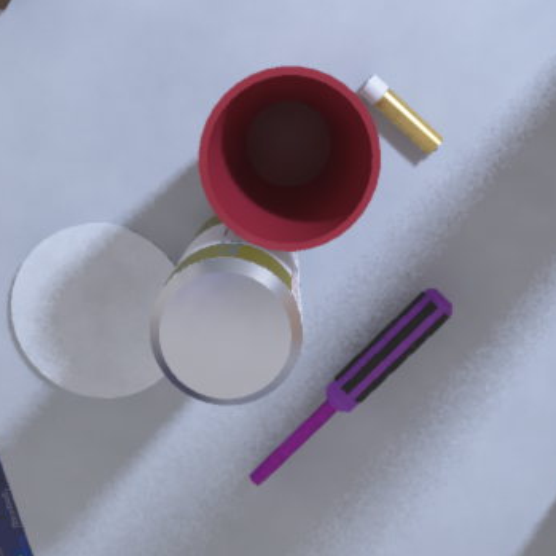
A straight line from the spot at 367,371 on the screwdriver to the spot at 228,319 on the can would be 14 centimetres long.
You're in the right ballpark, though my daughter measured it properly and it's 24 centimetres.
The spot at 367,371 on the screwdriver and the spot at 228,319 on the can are 24 centimetres apart.
